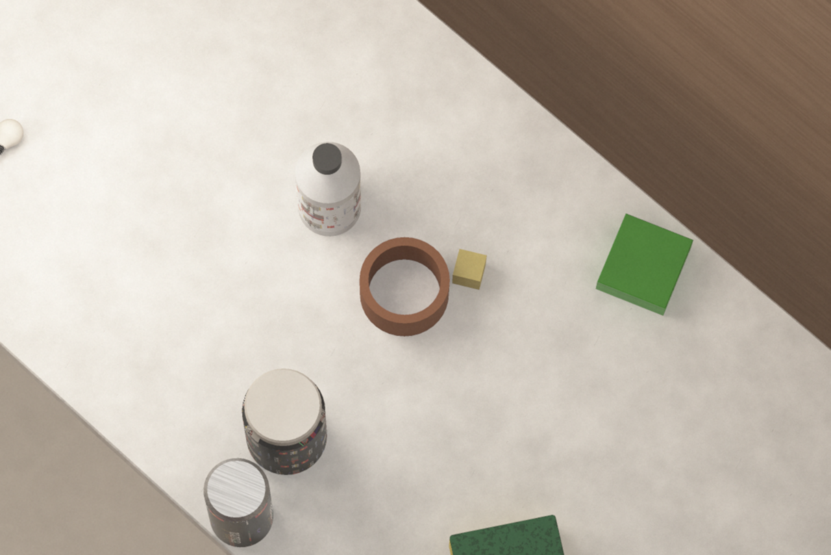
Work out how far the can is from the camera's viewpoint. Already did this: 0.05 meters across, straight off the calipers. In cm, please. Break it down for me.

Actual size = 5.0 cm (your figure)
Edge pixels: (207, 509), (270, 496)
Size in the image = √((270 - 207)² + (509 - 496)²) = 64 px
Focal length ≈ 3050 px
Depth = focal length × actual size / size in the image = 3050 × 5.0 / 64 = 238.3 cm
